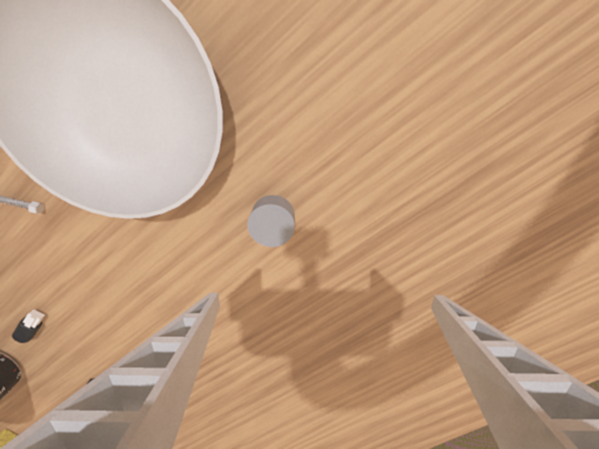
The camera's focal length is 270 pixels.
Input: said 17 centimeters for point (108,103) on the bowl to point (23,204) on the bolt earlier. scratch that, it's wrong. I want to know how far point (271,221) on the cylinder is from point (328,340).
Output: approx. 17 centimeters
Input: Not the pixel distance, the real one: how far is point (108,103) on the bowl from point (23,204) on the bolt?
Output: approx. 12.2 centimeters
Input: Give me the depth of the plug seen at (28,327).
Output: approx. 28.4 centimeters
